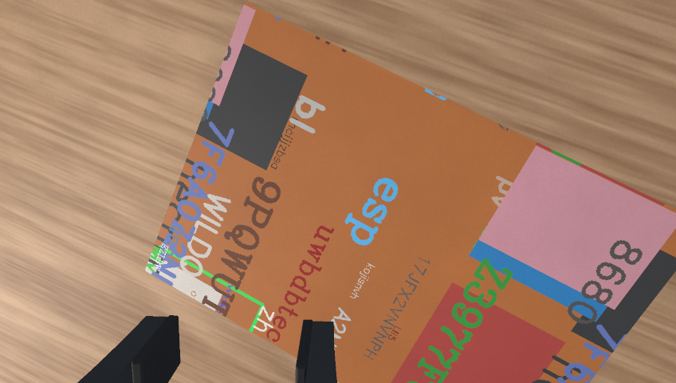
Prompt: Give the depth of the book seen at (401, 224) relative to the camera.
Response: 15 cm

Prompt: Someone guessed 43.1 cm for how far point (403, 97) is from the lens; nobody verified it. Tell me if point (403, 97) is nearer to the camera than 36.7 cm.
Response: yes

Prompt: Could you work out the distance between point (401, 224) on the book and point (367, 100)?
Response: 4.8 cm

